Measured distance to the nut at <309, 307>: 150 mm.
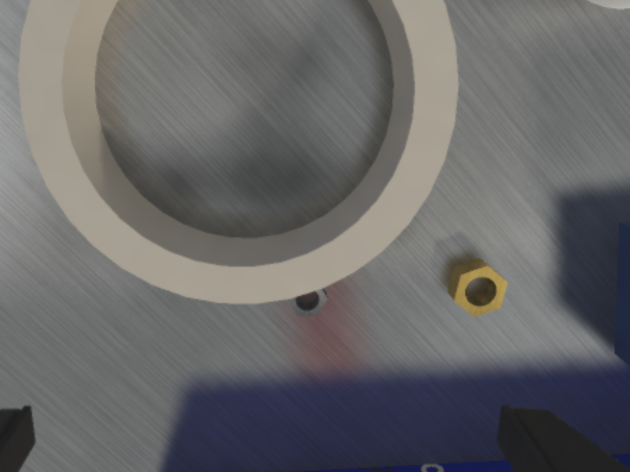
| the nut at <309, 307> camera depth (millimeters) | 150 |
